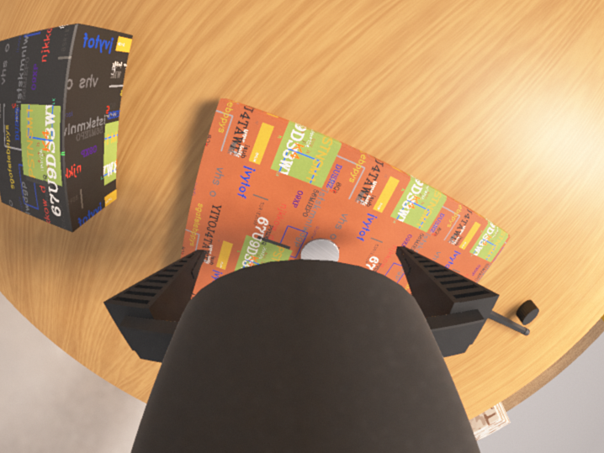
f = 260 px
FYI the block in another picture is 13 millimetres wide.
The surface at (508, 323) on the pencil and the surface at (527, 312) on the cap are 22 millimetres apart.
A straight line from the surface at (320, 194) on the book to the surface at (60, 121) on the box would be 123 millimetres long.
